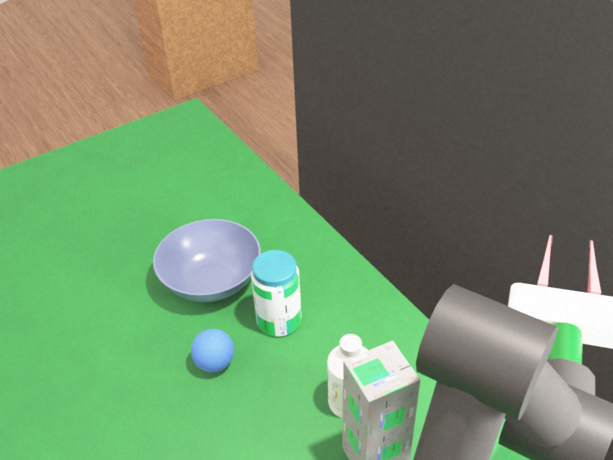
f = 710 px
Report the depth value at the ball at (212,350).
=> roughly 108.7 cm
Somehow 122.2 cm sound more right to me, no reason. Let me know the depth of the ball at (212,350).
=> roughly 108.7 cm
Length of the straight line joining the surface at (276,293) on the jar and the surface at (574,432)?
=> roughly 47.9 cm
